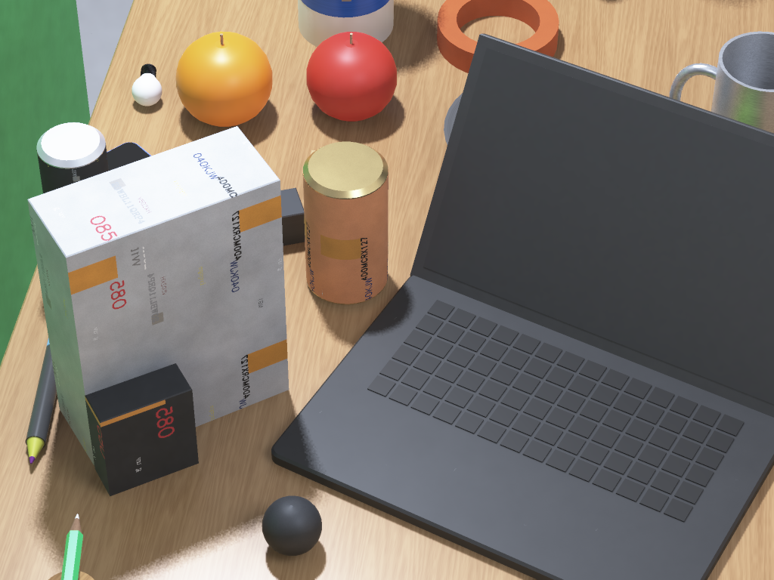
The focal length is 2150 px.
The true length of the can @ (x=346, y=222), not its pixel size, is 0.13 meters.
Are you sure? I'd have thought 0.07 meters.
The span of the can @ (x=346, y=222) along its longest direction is 0.13 meters.
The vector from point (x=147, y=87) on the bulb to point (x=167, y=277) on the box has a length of 0.41 meters.
